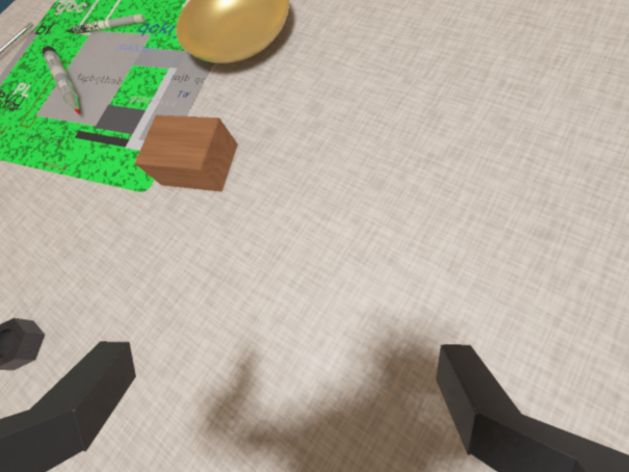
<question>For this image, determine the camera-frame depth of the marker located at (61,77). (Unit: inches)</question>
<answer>14.7 inches</answer>
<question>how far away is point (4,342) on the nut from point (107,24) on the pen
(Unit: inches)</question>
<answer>13.5 inches</answer>
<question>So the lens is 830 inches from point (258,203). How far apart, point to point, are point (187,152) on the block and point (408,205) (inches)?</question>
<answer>6.6 inches</answer>
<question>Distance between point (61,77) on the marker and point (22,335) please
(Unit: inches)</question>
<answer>10.5 inches</answer>
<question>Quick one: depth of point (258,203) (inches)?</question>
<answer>That 830 inches doesn't fit this picture. I'd estimate 11.2 inches.</answer>
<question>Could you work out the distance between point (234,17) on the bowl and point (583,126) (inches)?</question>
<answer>13.1 inches</answer>
